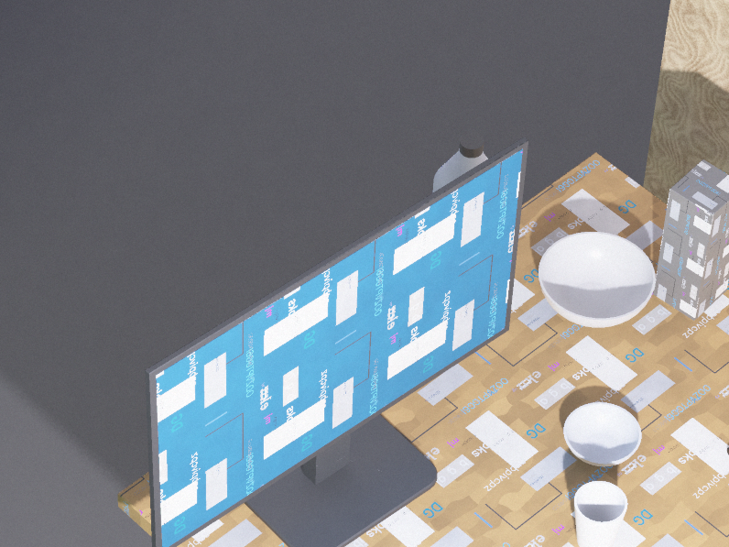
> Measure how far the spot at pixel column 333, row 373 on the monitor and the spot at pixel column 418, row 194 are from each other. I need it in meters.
approximately 1.5 m
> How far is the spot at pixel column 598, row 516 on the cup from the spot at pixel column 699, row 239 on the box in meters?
approximately 0.39 m
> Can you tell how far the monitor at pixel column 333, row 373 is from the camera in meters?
approximately 3.57 m
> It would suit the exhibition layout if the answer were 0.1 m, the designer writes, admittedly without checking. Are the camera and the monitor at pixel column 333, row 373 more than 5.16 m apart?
no
